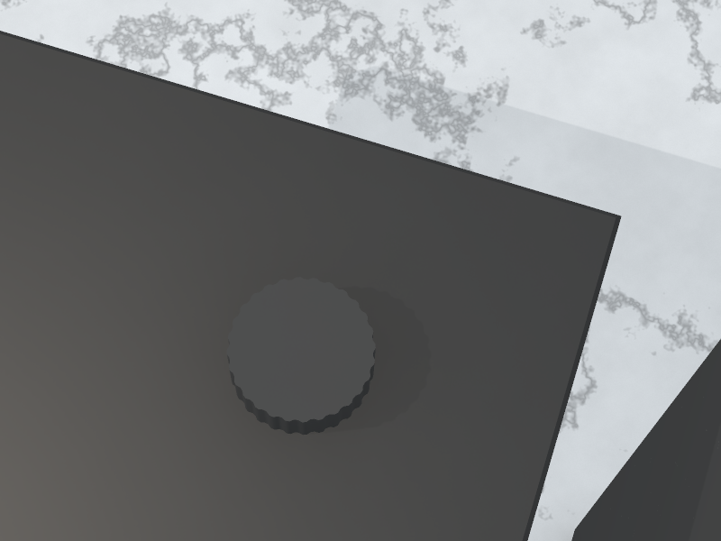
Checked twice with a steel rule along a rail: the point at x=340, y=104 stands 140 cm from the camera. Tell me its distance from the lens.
140 cm
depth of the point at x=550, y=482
133.8 cm
